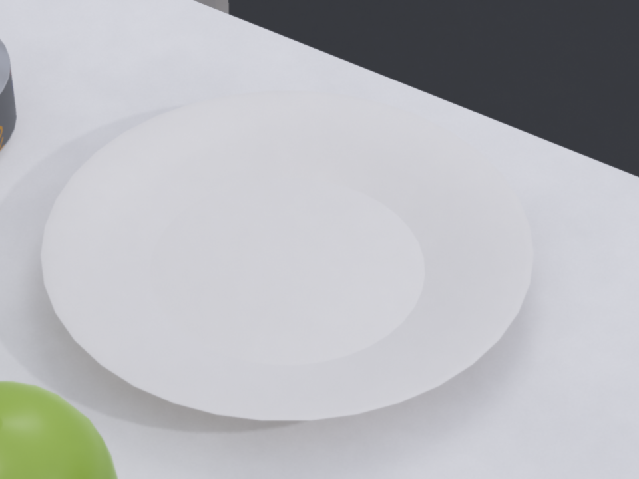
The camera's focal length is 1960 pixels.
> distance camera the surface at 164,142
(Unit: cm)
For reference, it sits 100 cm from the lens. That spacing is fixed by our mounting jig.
Based on your figure, 100 cm.
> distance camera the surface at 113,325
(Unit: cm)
It's 90 cm away.
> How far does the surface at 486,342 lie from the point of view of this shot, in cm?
89 cm.
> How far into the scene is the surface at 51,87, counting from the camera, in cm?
That's 106 cm.
